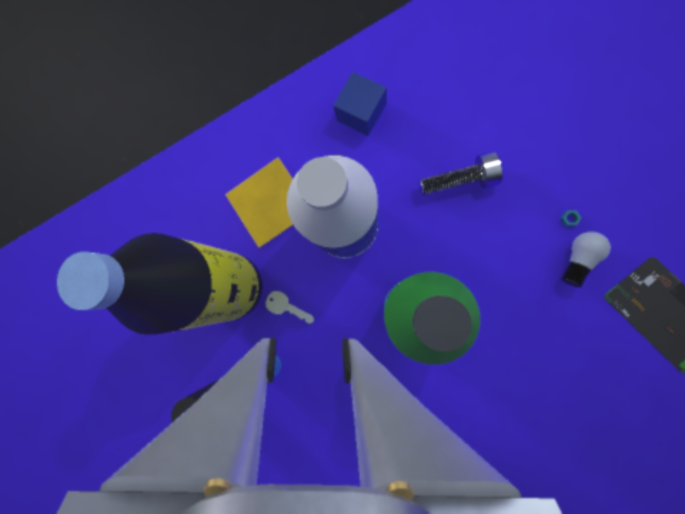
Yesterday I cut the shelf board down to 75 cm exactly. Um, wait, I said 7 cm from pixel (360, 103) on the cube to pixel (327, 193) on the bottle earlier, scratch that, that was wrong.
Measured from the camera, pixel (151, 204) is 44 cm away.
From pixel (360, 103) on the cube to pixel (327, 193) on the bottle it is 17 cm.
